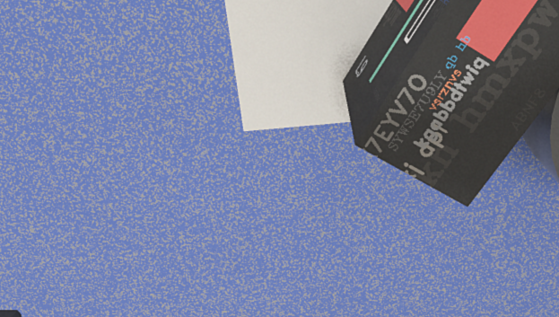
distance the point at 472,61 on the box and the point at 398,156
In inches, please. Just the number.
1.6
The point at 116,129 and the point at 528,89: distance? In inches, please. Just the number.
7.8
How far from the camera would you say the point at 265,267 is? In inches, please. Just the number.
13.5
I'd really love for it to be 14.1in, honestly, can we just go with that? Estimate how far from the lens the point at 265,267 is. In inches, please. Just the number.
13.5
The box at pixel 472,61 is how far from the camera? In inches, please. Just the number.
8.2
